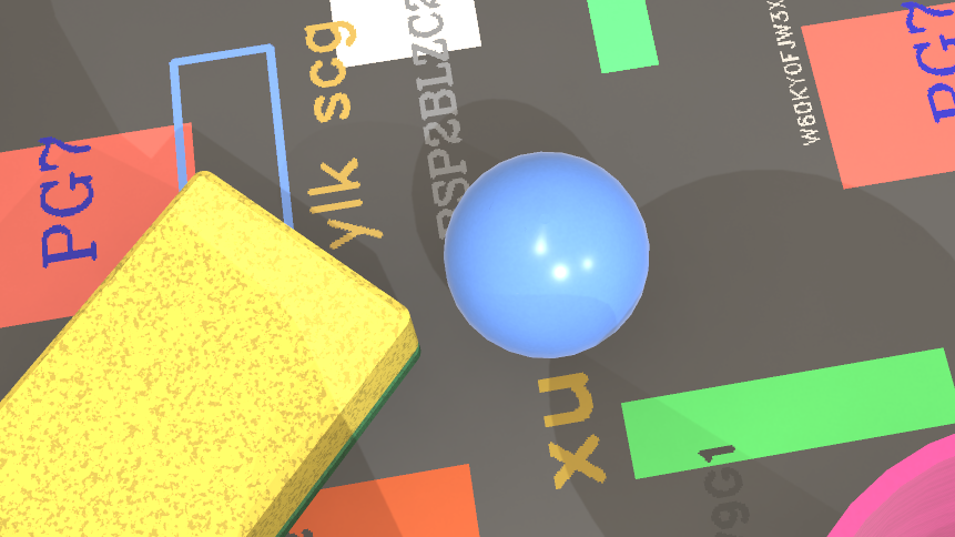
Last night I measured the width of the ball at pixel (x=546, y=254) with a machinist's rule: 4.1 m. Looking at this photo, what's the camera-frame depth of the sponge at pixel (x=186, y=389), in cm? The sponge at pixel (x=186, y=389) sits about 31.4 cm away.
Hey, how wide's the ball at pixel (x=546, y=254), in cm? 4.1 m can't be right. It looks like about 4.1 cm.
